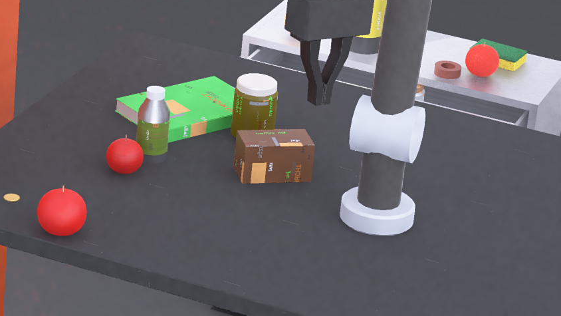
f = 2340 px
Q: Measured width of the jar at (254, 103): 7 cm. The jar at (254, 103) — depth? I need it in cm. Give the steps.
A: Actual span ≈ 7.0 cm, as given
Edge pixels: (233, 104), (276, 108)
Span in pixels = sqrt((276 - 233)^2 + (108 - 104)^2) = 43 px
Depth = focal length * actual span / span in pixels = 2340 * 7.0 / 43 = 380.9 cm
